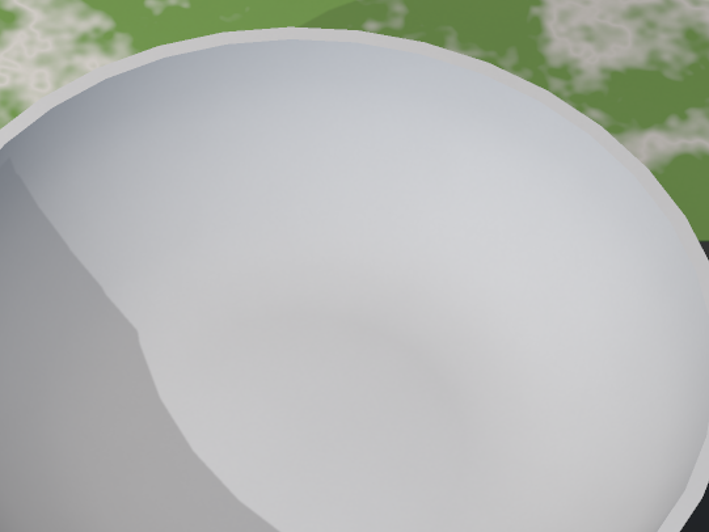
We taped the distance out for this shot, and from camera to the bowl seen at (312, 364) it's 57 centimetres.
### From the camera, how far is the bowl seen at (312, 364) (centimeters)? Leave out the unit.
57

